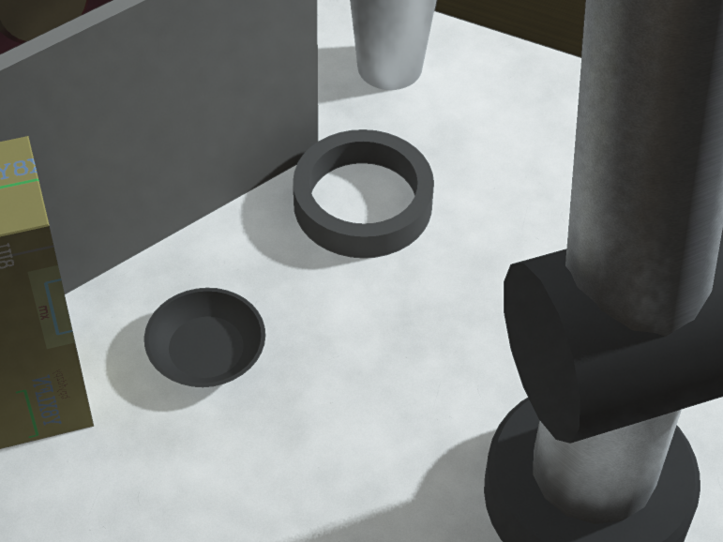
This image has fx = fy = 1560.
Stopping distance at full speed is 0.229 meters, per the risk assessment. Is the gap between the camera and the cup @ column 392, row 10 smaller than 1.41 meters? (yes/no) Yes
